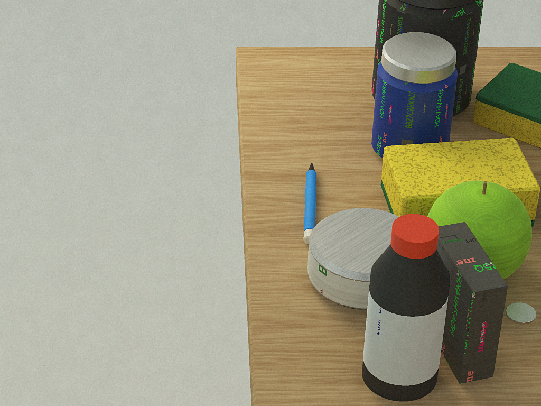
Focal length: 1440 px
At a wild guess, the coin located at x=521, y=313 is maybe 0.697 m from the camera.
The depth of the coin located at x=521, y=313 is 1.051 m.
